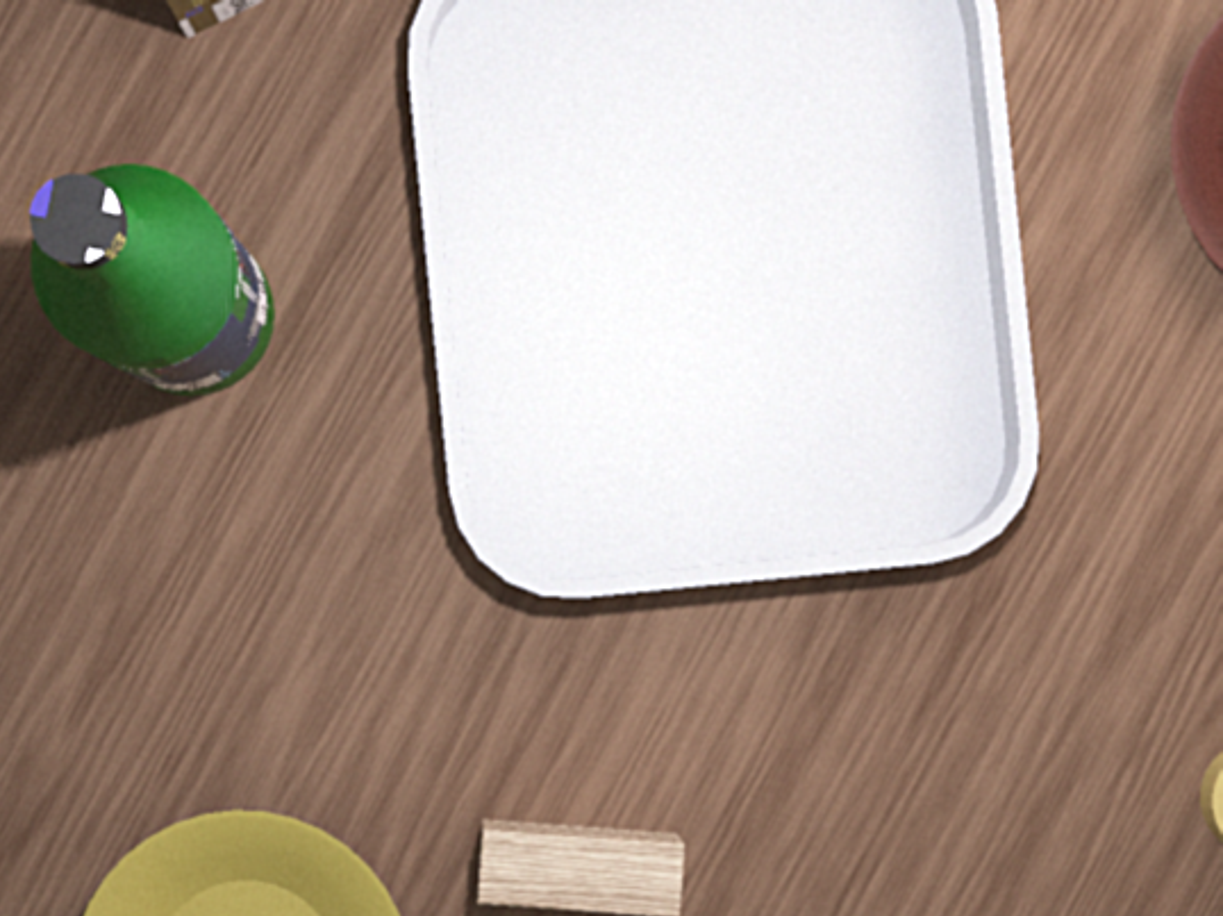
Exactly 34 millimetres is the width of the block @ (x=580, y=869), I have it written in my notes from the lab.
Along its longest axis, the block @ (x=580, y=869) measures 83 millimetres.
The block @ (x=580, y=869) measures 34 millimetres across.
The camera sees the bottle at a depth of 788 millimetres.
